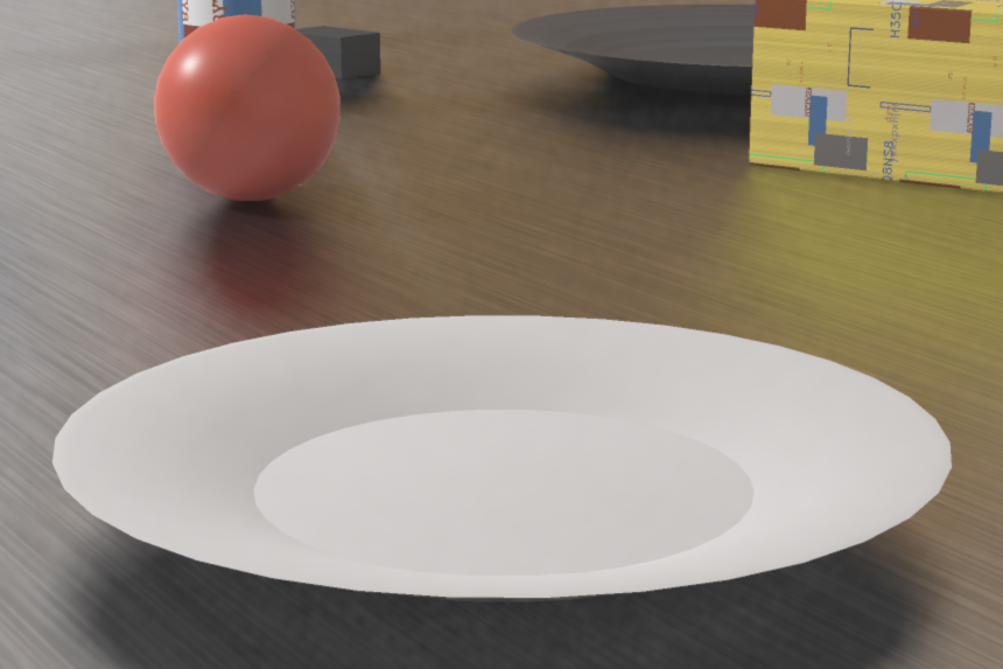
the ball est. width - 6.5 cm
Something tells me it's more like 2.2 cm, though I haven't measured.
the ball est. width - 6.5 cm
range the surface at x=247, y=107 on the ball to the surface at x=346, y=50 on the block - 33.5 cm
